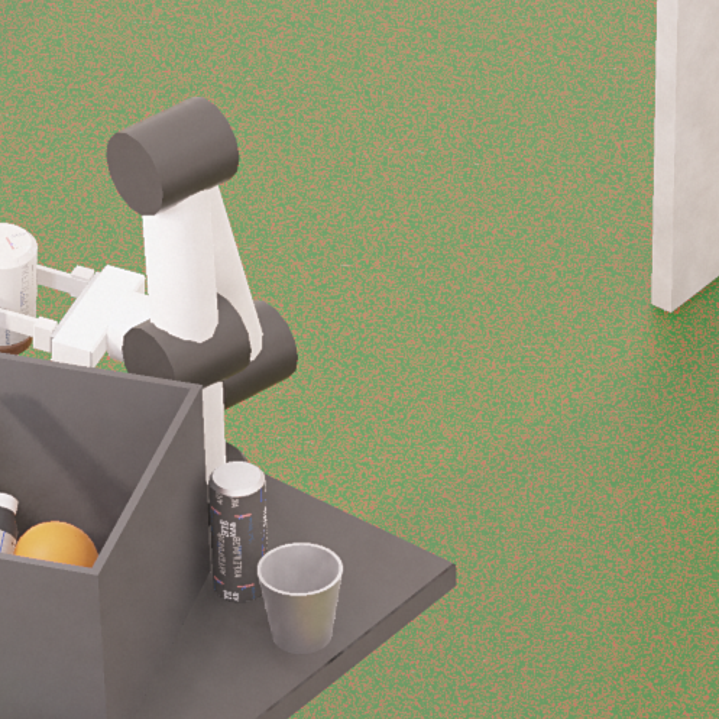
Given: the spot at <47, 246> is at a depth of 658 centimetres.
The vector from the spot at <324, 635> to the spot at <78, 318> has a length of 48 centimetres.
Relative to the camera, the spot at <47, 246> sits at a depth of 658 centimetres.
